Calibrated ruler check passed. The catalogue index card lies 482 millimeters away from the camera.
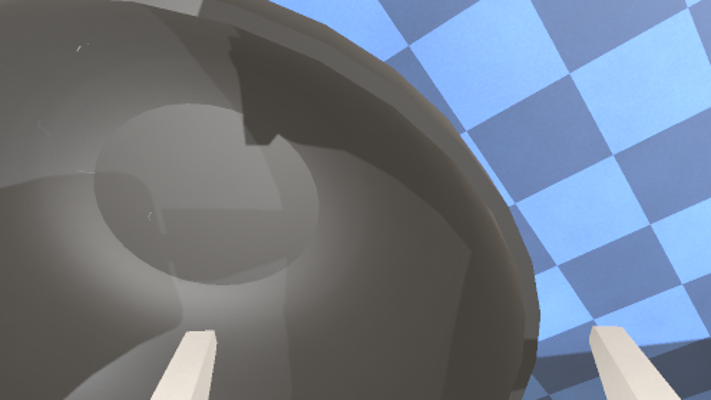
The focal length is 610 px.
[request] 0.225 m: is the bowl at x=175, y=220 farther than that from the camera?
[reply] No
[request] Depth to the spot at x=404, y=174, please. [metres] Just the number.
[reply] 0.157
